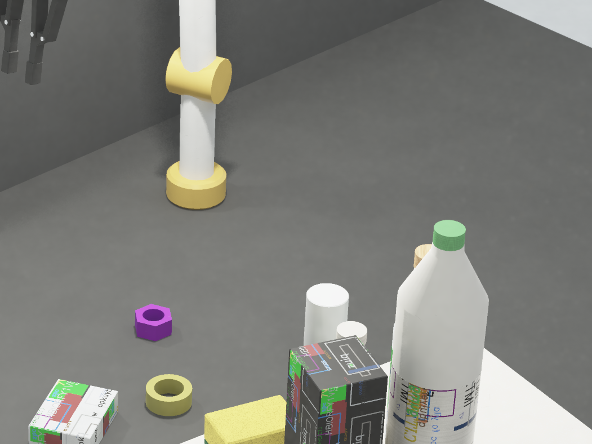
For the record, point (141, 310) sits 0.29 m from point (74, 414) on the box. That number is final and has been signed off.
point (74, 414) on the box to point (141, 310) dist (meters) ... 0.29
